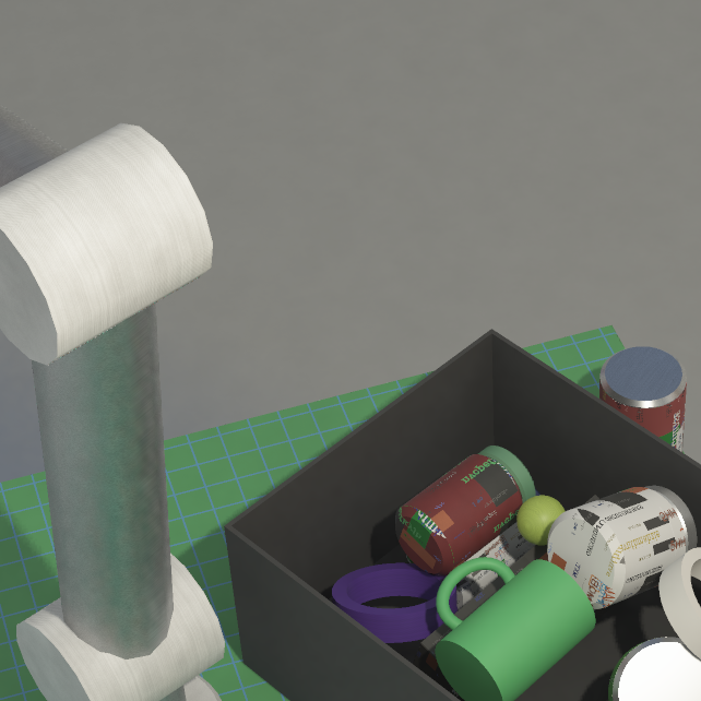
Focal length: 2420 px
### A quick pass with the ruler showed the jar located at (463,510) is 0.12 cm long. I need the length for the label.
It looks closer to 0.12 metres, so I'd double-check that 0.12 cm.

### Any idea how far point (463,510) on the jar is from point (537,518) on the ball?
roughly 0.06 metres

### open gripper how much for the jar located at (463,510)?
Something like 0.06 metres.

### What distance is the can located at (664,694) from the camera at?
I'd say 1.8 metres.

